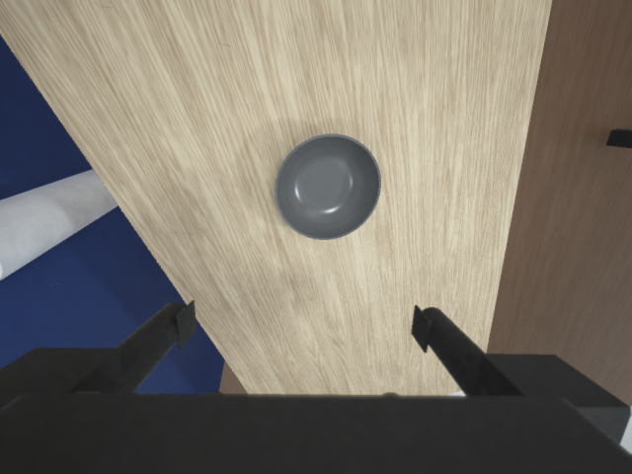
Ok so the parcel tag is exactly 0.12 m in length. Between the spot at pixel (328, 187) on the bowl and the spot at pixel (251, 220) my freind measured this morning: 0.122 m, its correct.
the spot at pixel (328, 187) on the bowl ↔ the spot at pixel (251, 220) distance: 0.122 m
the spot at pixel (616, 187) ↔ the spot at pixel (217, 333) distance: 2.326 m
